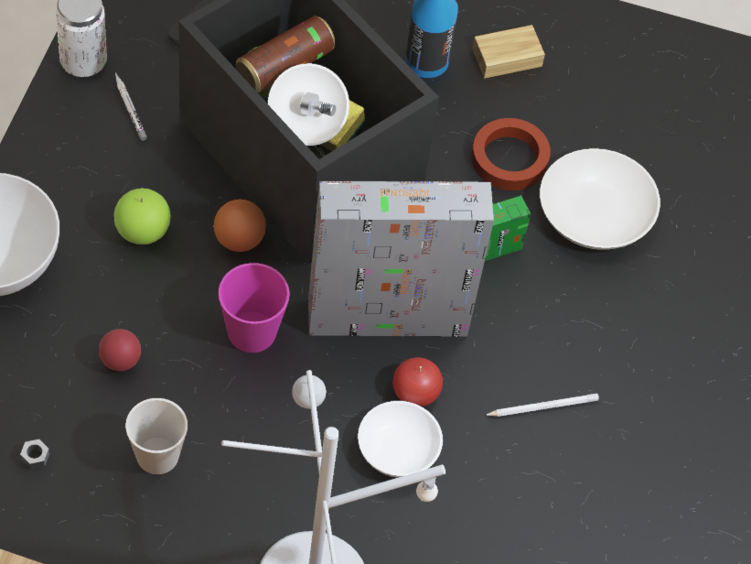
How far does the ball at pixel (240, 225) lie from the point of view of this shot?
I'd estimate 9.2 feet.
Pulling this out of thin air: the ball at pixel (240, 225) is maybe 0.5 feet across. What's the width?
It's about 0.2 feet across.
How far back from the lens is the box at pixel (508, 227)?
Roughly 9.1 feet from the viewpoint.
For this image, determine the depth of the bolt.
9 feet, roughly.
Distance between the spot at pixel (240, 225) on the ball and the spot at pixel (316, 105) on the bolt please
I'd say 0.6 feet.
